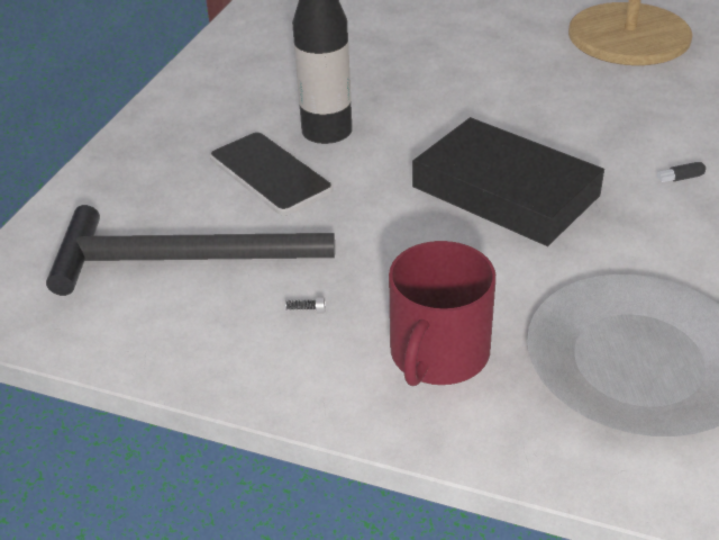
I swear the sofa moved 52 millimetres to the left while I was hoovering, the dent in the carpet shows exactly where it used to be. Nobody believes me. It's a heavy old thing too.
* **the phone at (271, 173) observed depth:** 1053 millimetres
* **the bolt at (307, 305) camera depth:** 889 millimetres
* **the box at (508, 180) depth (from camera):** 981 millimetres
